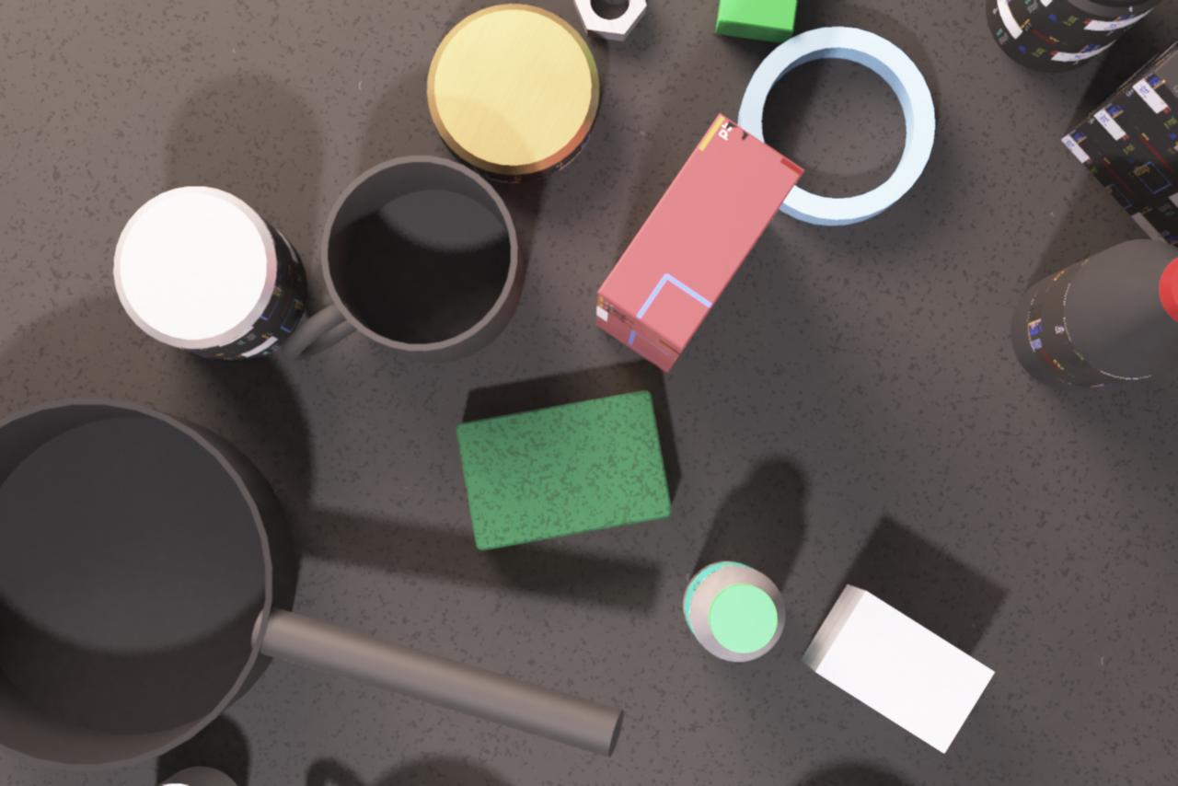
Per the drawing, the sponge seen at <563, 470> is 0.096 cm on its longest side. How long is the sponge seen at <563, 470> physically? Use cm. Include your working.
0.096 cm can't be right, so I'll go by the picture.
Distance from the camera ≈ 99.0 cm
Edges: (467, 487), (660, 453)
Size in the image = √((660 − 467)² + (487 − 453)²) = 196 px
Focal length ≈ 2030 px
Physical size = distance from the camera × size in the image / focal length = 99.0 × 196 / 2030 = 9.6 cm
